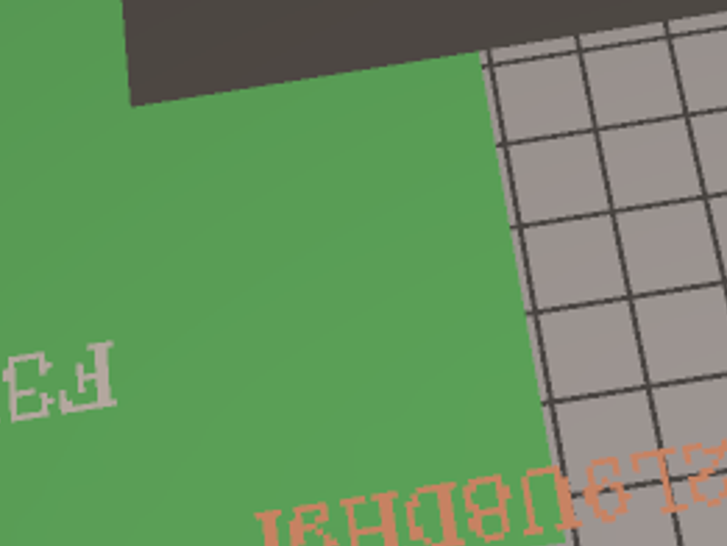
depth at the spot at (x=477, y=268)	17 centimetres.
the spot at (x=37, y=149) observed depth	18 centimetres.
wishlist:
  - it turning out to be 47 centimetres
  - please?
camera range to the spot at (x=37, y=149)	18 centimetres.
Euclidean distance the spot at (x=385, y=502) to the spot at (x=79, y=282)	4 centimetres.
